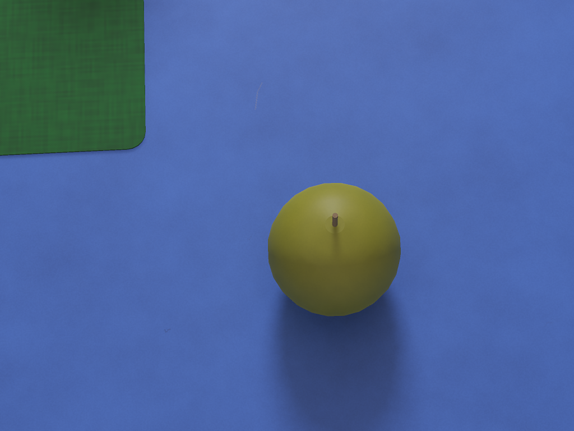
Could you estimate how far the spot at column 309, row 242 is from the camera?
~0.783 m

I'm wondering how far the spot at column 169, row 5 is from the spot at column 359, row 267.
~0.203 m

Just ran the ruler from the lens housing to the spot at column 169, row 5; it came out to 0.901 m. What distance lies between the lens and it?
0.901 m

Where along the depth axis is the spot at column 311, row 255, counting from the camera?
~0.782 m

